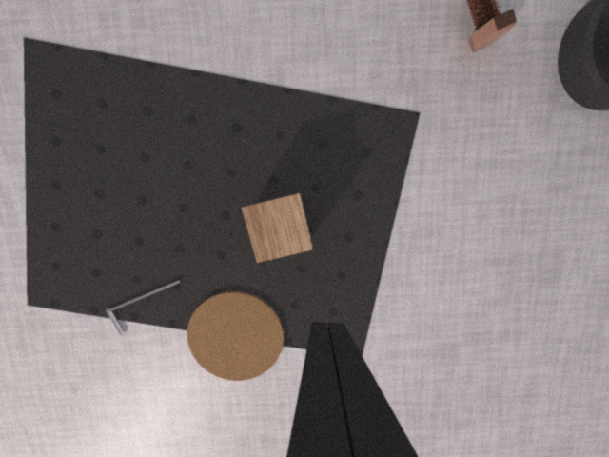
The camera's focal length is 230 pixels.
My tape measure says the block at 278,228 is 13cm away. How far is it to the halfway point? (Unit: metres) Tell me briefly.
That comes to 0.065m.
